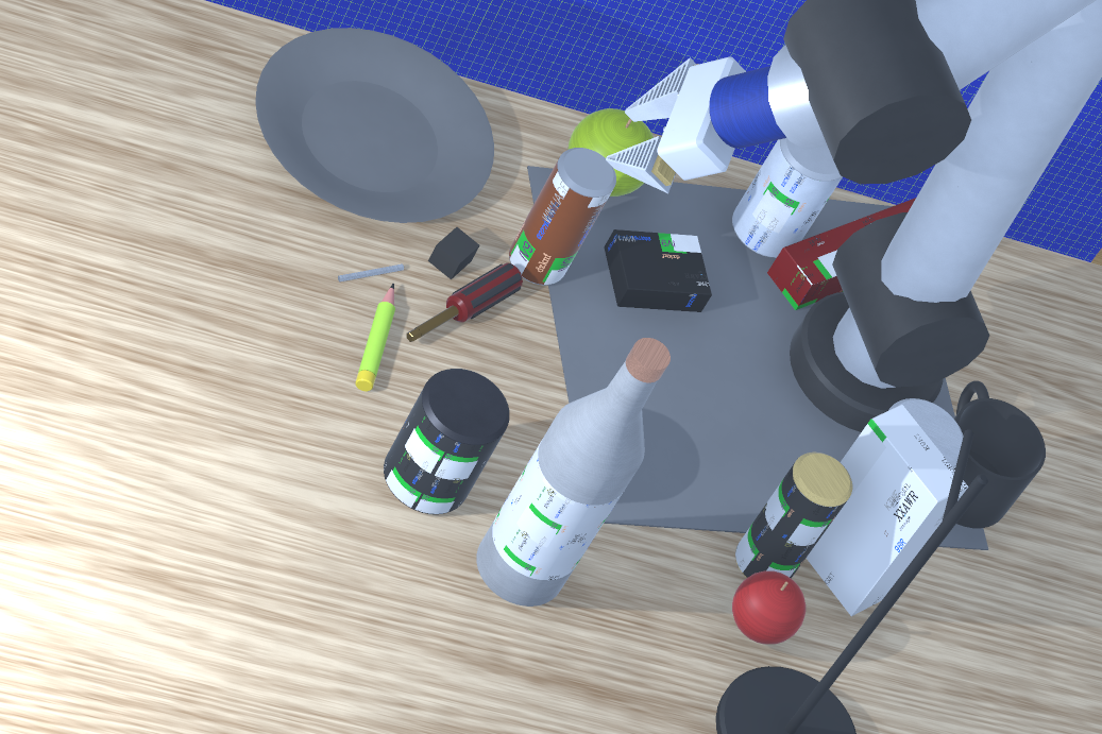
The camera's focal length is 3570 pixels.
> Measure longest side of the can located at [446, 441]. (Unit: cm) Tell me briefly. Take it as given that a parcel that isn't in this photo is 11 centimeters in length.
I'd put the can located at [446, 441] at 13 centimeters.
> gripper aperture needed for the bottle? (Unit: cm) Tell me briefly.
I'd put it at 7 centimeters.
